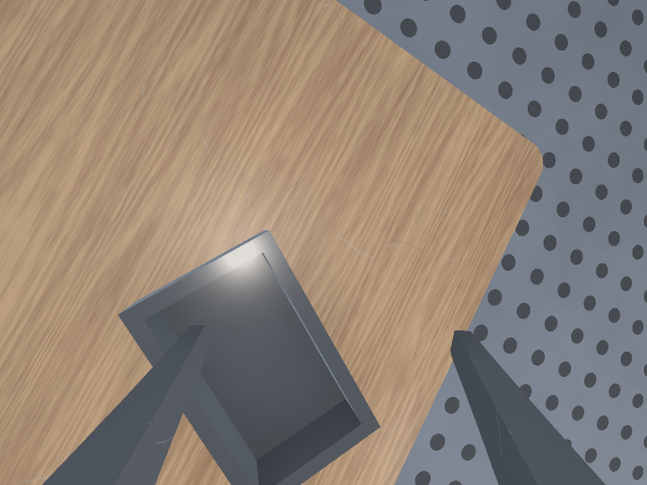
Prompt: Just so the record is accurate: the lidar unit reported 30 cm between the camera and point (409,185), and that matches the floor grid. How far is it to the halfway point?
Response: 15 cm

